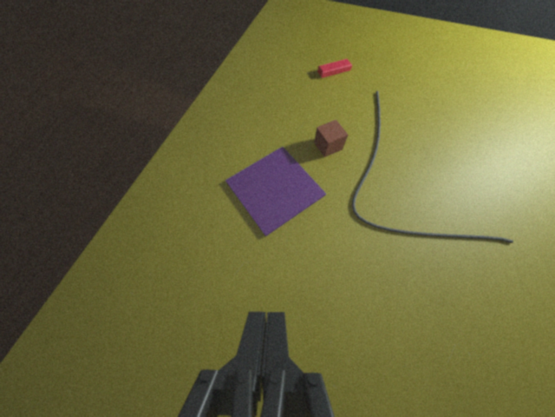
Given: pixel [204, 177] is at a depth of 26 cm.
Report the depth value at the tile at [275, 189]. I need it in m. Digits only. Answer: 0.247
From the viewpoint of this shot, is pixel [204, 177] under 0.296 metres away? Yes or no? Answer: yes
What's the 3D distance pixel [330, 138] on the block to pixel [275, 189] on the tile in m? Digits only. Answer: 0.084
